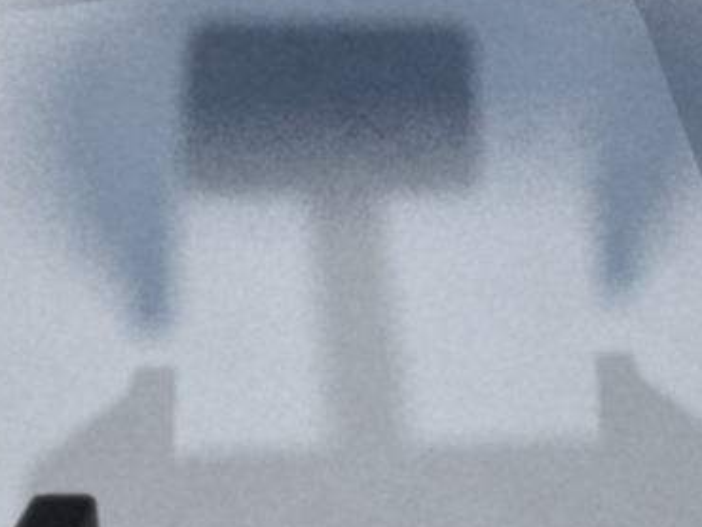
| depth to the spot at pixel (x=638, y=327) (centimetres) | 18 |
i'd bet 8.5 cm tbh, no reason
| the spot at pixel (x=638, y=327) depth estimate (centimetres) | 18 |
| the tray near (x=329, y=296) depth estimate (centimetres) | 17.5 |
